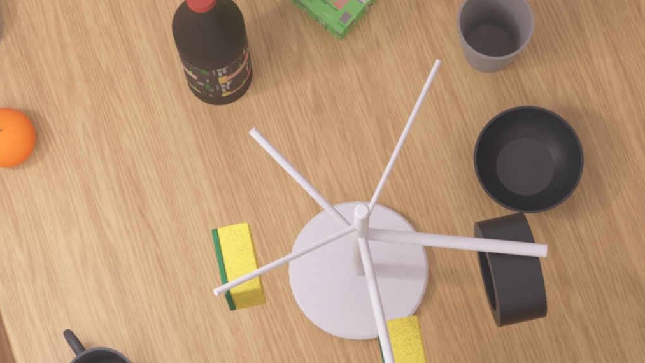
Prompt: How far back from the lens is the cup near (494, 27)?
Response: 2.17 meters

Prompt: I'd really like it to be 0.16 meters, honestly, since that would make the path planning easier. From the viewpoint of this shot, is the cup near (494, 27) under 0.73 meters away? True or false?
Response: false

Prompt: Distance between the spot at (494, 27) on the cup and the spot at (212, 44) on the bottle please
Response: 0.38 meters

